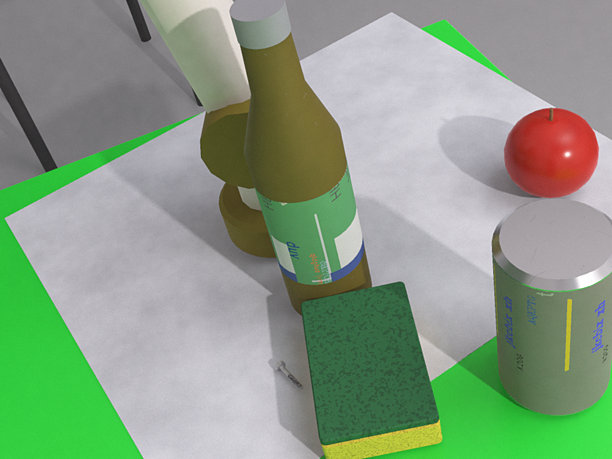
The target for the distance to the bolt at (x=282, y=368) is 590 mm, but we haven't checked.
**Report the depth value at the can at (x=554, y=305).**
around 431 mm

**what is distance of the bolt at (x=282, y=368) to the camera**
around 561 mm

